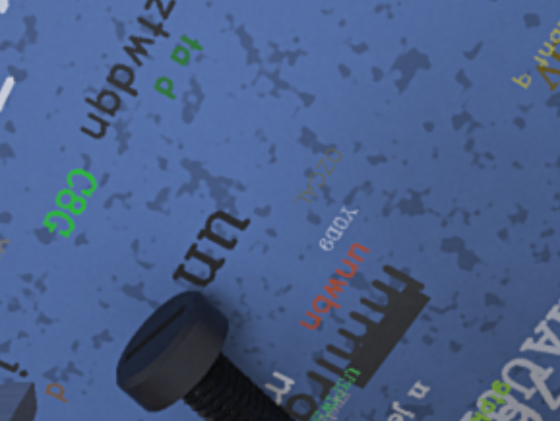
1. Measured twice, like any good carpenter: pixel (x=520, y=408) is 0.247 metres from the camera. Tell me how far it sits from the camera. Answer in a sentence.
It's 0.247 metres, as stated.
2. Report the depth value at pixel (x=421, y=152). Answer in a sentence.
The camera is 0.21 metres from pixel (x=421, y=152).
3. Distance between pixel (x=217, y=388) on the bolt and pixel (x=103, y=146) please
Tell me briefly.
Straight line: 0.083 metres.
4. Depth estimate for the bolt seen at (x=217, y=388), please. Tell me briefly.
0.203 metres from the camera.
